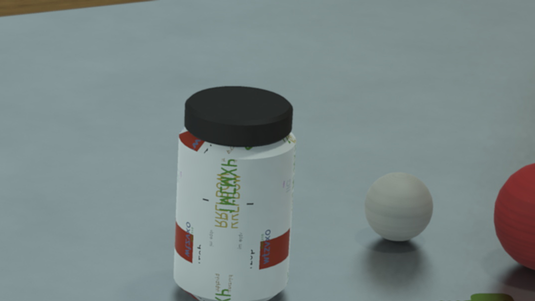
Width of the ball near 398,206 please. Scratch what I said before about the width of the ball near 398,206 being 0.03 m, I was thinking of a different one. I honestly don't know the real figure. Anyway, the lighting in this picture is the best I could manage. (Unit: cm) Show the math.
Distance from the camera: about 132.1 cm
Edge pixels: (374, 182), (422, 230)
Size in the image = sqrt((422 - 374)^2 + (230 - 182)^2) = 68 px
Focal length: about 2300 px
Real size = distance from the camera * size in the image / focal length = 132.1 * 68 / 2300 = 3.9 cm
